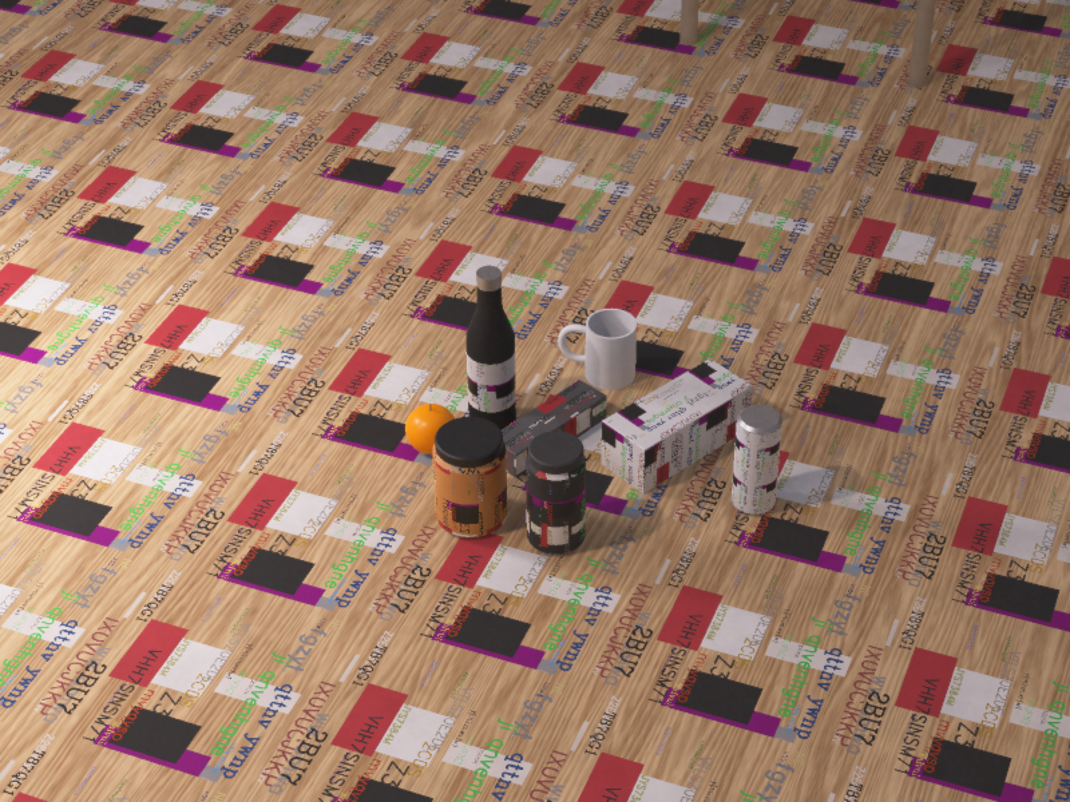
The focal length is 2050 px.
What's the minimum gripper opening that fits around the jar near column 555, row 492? roughly 0.07 meters
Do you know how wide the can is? roughly 0.05 meters
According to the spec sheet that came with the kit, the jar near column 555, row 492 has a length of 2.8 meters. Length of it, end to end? I think there's been a mix-up: it looks like 0.15 meters, not 2.8 meters.
